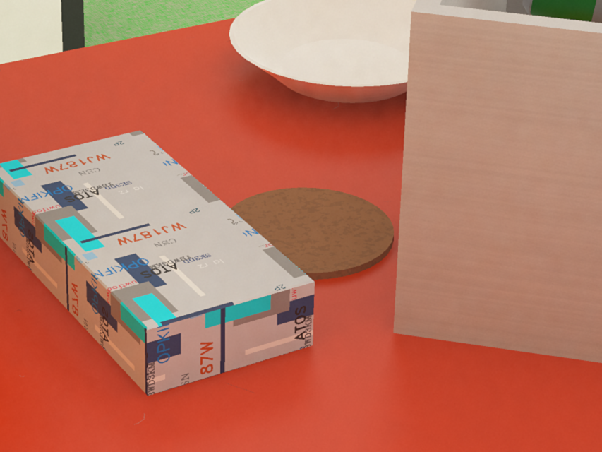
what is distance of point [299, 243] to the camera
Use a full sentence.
Measured from the camera, point [299, 243] is 105.9 cm away.

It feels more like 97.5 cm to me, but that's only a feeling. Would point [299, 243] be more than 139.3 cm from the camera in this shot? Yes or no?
no

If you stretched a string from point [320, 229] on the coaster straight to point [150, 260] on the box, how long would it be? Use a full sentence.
As the crow flies, point [320, 229] on the coaster to point [150, 260] on the box is 13 cm.

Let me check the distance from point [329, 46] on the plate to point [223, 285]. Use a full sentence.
Between point [329, 46] on the plate and point [223, 285], the distance is 35.6 cm.

